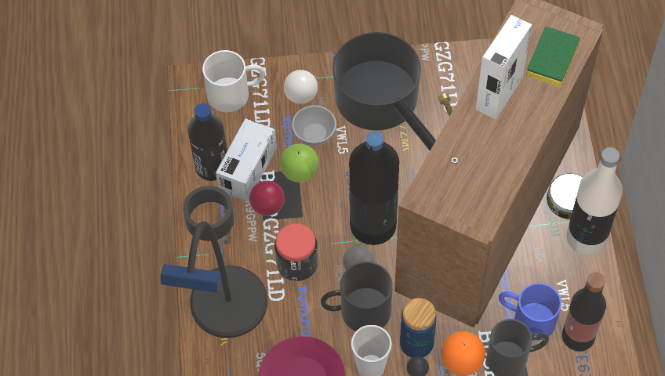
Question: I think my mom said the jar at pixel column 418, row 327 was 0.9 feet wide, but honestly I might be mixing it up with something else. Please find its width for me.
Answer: Approximately 0.2 feet

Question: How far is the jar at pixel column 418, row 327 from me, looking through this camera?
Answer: Approximately 8.3 feet

